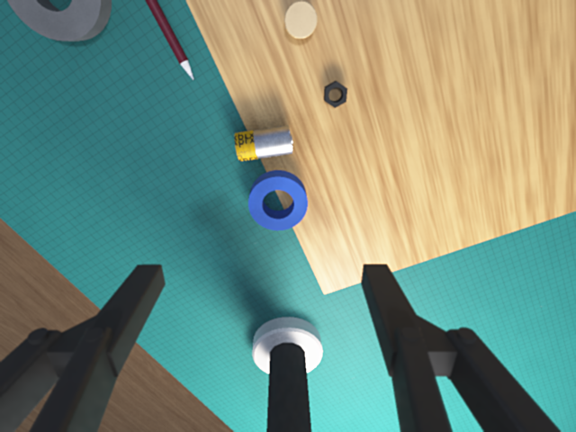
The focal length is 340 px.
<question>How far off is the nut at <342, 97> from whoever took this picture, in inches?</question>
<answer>I'd say 11.9 inches.</answer>
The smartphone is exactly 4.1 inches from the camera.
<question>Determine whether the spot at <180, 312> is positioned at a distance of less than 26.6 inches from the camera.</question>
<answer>Yes.</answer>
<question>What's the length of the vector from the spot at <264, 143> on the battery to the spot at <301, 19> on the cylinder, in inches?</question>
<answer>About 4 inches.</answer>
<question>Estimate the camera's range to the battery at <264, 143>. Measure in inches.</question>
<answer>The camera is 11.9 inches from the battery at <264, 143>.</answer>
